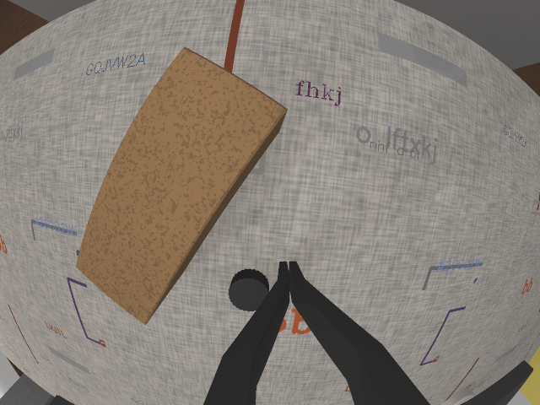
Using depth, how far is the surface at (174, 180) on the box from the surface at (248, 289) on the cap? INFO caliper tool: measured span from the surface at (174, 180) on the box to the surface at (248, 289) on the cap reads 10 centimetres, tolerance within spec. 10 centimetres.
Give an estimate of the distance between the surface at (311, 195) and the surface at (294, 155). ~3 centimetres.
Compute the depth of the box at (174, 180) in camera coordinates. ~8.5 centimetres.
